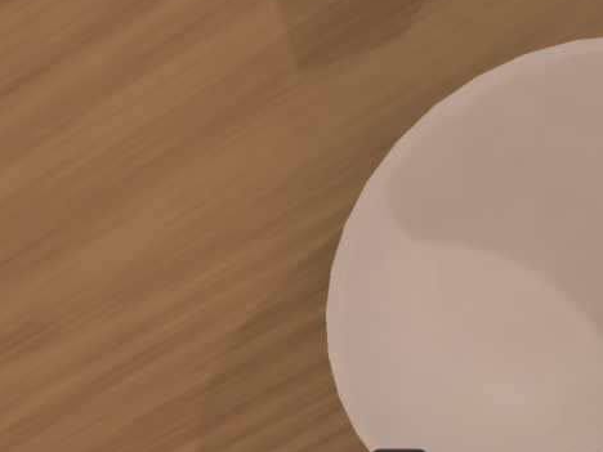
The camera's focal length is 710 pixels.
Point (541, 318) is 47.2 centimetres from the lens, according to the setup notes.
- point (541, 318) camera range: 47.2 centimetres
